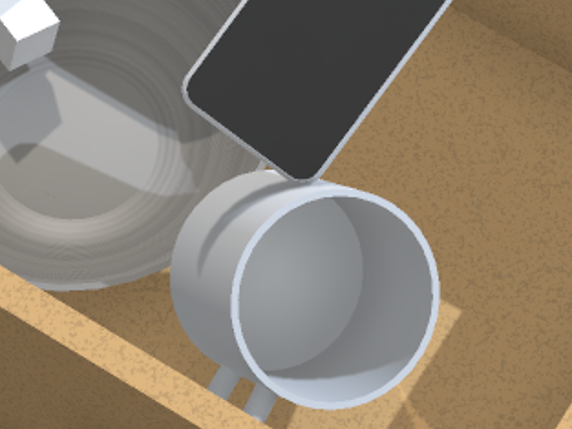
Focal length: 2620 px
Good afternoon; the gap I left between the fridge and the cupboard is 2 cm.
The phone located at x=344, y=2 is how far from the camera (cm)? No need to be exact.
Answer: It's about 106 cm away.
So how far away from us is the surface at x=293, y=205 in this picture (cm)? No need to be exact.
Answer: 104 cm from the camera.
